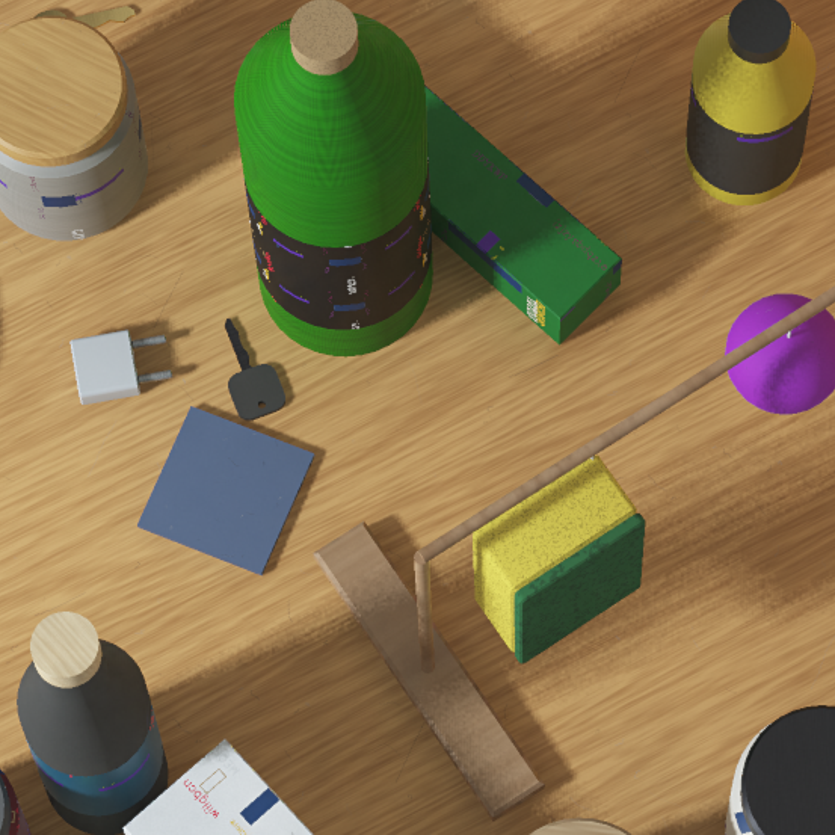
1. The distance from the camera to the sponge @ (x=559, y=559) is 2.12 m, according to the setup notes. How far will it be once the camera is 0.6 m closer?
1.52 m
